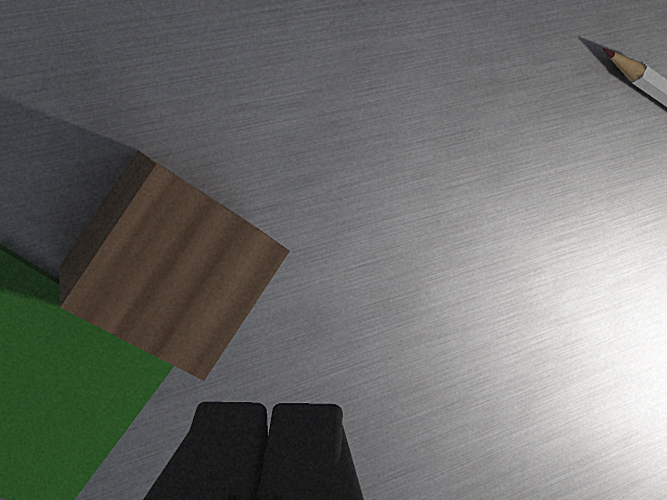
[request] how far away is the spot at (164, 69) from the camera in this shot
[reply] Roughly 18 cm from the viewpoint.
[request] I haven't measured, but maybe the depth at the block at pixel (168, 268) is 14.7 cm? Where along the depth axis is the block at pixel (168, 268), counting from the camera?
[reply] 15.4 cm or so.
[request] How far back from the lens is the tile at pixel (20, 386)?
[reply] Close to 17.8 cm.
